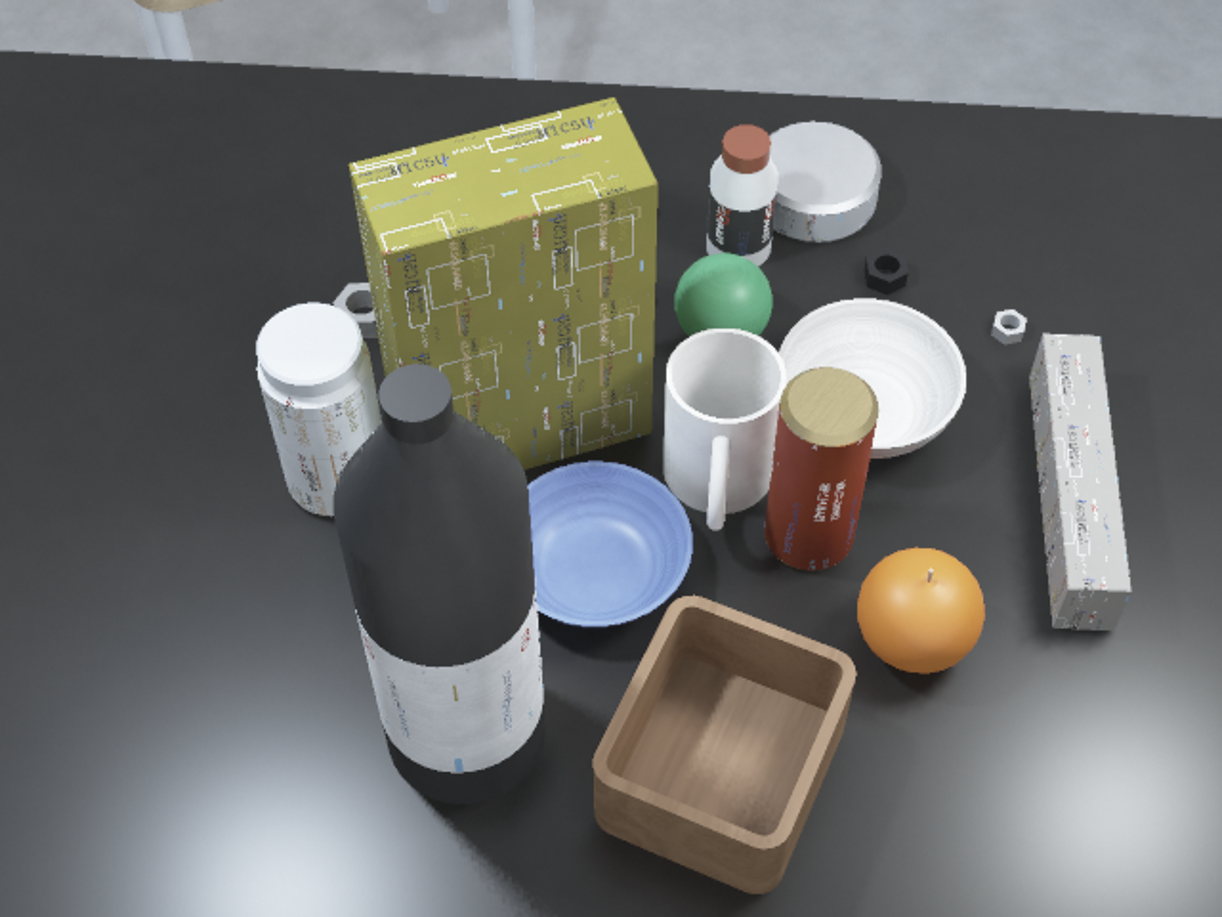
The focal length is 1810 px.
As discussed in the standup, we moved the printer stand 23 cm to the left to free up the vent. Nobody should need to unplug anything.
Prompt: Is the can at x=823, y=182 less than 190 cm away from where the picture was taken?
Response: Yes.

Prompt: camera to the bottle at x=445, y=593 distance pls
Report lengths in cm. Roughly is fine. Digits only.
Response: 80

